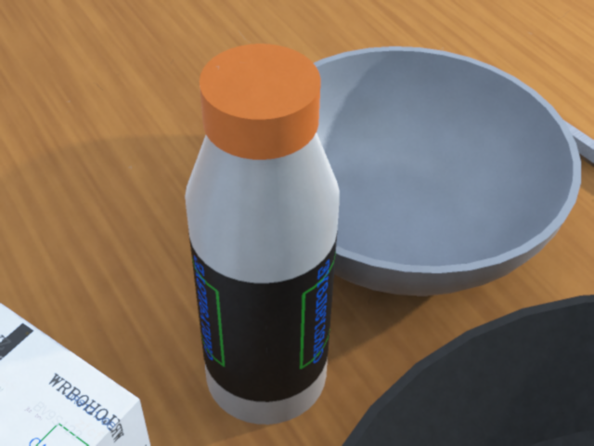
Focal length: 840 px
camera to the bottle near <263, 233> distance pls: 0.22 metres
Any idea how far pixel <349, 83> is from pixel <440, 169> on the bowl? 0.055 metres
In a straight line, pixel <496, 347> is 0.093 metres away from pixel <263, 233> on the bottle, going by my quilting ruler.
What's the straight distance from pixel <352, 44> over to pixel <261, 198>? 0.245 metres
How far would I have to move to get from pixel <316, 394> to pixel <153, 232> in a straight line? 0.103 metres
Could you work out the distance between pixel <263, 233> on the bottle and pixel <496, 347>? 0.093 metres
